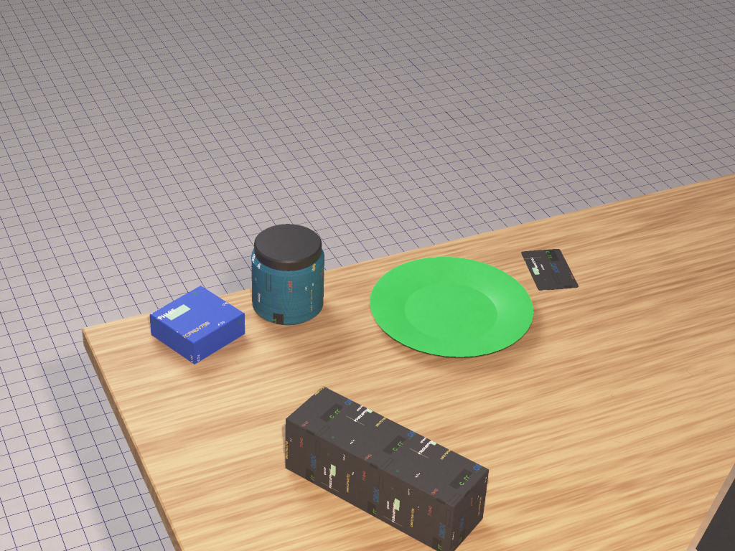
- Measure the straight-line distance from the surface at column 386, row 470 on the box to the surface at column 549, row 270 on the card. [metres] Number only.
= 0.5
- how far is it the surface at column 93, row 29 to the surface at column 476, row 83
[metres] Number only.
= 1.23
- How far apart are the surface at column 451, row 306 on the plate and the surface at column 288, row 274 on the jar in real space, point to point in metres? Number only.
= 0.22
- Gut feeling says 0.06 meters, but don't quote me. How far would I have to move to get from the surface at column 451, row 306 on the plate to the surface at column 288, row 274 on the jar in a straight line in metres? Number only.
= 0.22
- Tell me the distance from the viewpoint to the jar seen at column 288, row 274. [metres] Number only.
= 1.58
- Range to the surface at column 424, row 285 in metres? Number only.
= 1.7
